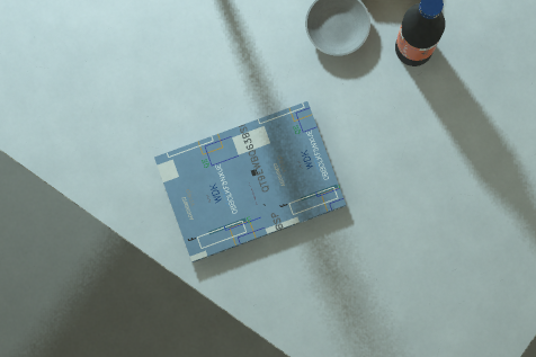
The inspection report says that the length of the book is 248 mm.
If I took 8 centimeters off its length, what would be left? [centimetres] 16.8 centimeters
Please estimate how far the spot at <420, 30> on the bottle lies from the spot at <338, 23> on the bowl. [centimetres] 20.4 centimeters
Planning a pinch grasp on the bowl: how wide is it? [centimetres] 9.7 centimeters
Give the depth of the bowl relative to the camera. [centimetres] 133.7 centimeters
